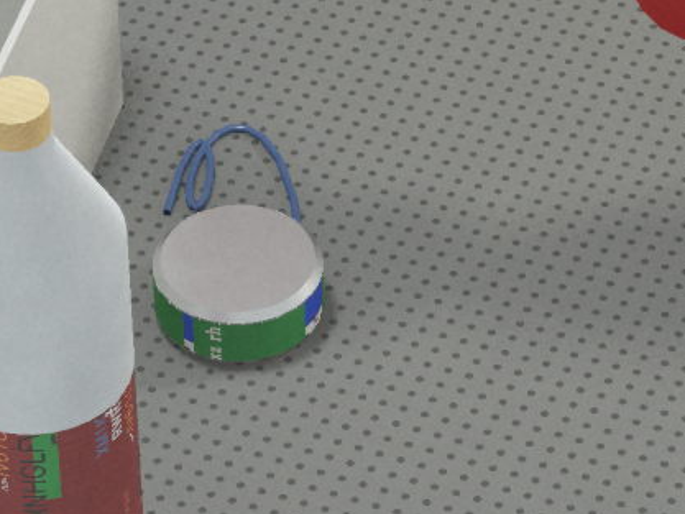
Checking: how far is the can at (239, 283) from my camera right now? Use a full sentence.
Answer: Relative to the camera, the can at (239, 283) sits at a depth of 2.1 m.
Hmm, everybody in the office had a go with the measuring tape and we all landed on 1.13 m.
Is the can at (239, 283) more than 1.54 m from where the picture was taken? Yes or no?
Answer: no
